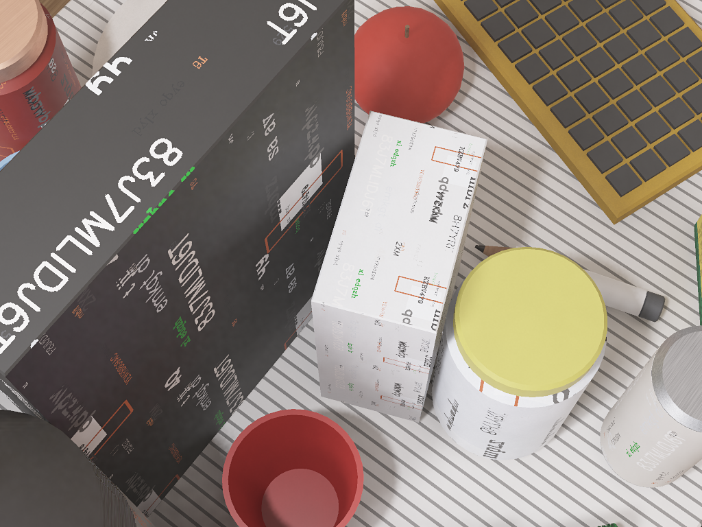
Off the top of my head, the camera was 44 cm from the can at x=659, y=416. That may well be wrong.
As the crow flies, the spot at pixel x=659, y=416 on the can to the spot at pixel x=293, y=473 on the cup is 21.4 cm.
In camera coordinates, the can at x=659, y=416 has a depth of 55.3 cm.
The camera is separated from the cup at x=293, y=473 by 65.8 cm.
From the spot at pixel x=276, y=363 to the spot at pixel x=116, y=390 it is 20.5 cm.
